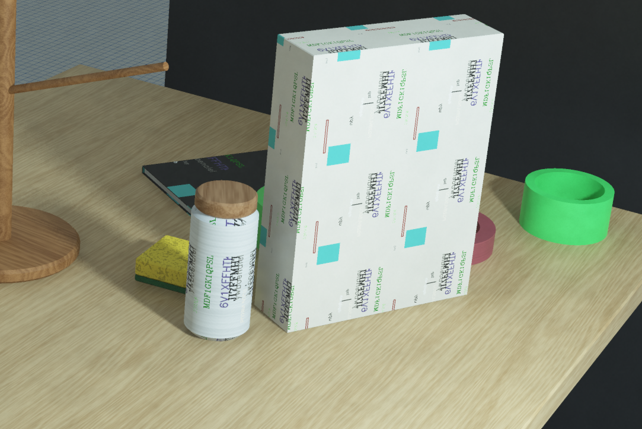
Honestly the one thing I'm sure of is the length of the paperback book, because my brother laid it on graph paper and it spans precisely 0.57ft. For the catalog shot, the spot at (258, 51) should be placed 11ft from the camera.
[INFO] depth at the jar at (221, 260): 5ft
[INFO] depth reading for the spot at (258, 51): 7.8ft
